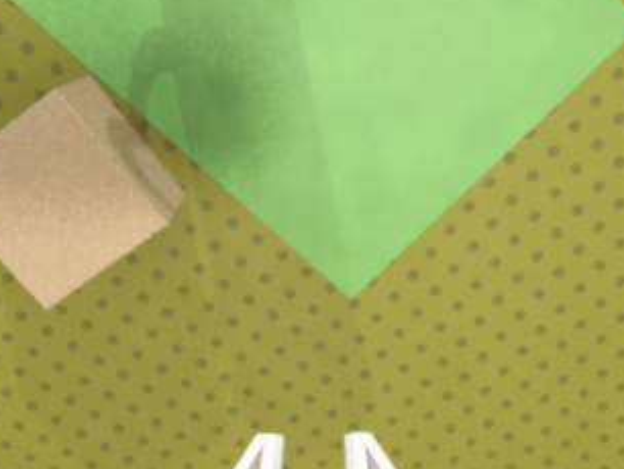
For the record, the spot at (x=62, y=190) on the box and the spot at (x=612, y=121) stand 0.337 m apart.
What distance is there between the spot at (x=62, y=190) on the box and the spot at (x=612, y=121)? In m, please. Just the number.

0.337

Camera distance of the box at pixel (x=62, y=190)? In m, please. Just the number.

0.392

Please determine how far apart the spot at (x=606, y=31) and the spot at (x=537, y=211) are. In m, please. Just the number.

0.118

